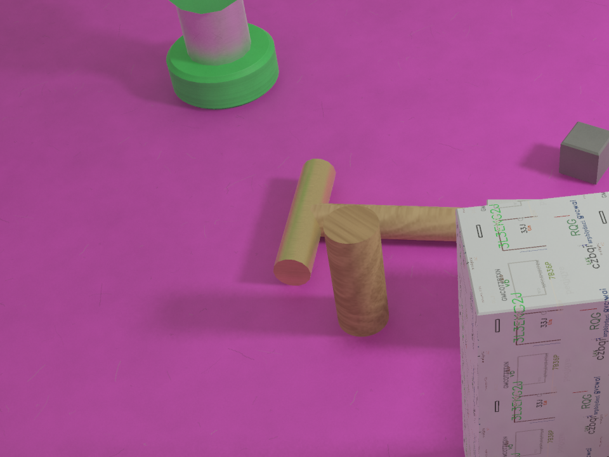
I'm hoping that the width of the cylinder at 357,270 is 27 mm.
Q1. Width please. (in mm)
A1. 34

